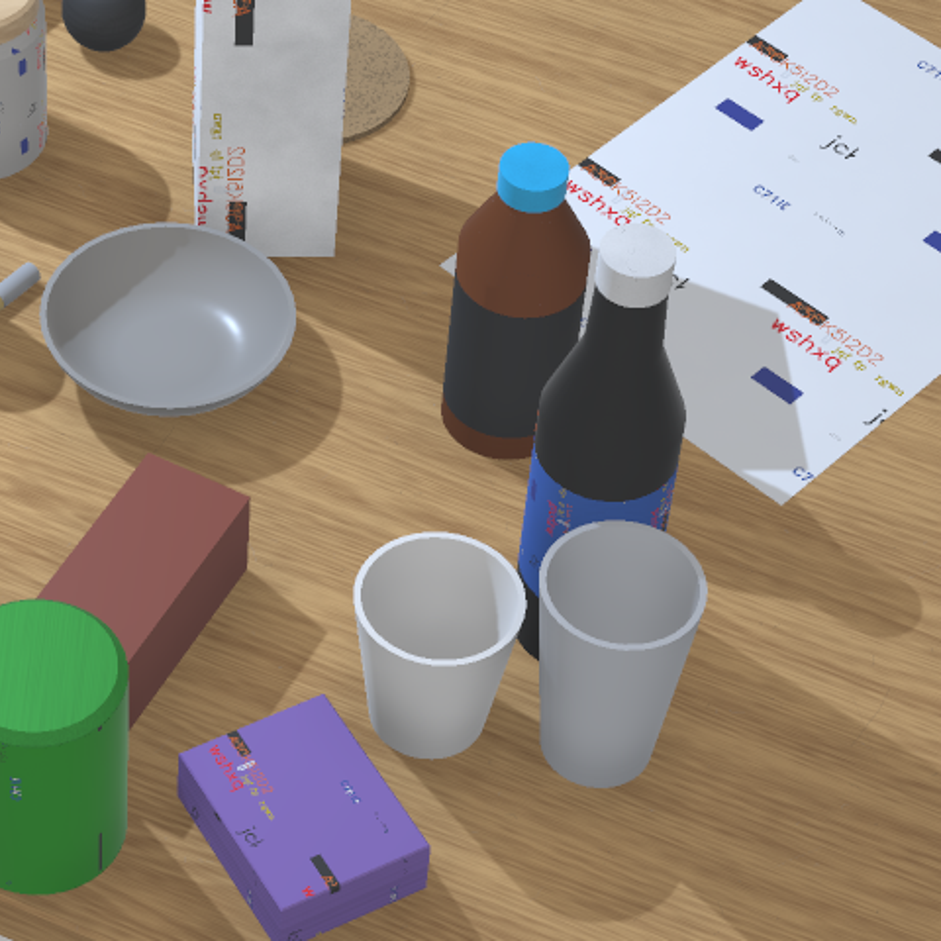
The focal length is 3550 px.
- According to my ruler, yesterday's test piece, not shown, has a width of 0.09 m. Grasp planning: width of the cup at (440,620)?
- 0.07 m
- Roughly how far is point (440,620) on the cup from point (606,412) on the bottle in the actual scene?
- 0.14 m
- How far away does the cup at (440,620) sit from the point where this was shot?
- 1.52 m
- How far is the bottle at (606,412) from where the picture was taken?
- 1.43 m
